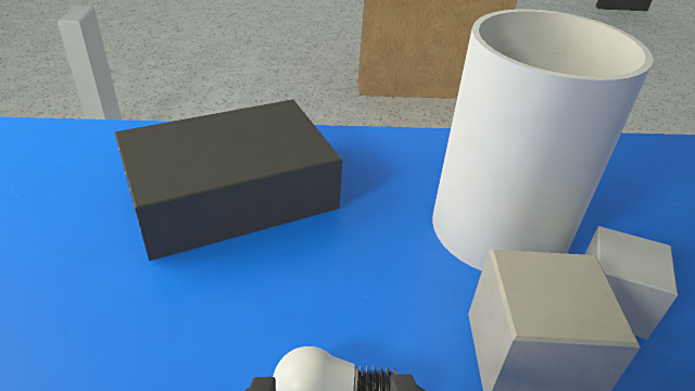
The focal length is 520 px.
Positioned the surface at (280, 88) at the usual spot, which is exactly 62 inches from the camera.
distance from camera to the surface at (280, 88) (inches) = 62
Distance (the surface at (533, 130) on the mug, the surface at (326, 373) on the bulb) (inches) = 3.8
